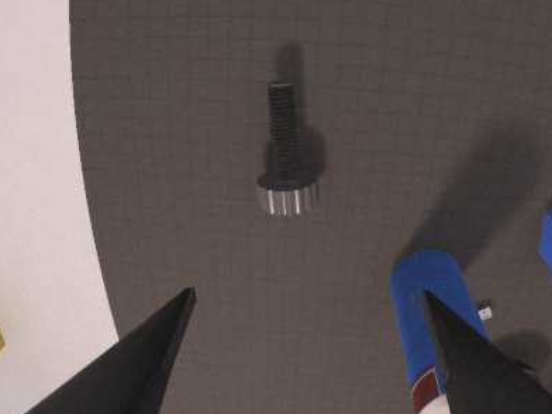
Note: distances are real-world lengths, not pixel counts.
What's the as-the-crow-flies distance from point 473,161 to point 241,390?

29.8 cm.

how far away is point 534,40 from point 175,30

22.9 cm.

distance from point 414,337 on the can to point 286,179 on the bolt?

12 cm.

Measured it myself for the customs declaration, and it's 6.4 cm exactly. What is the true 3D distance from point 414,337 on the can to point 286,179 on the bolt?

6.4 cm.

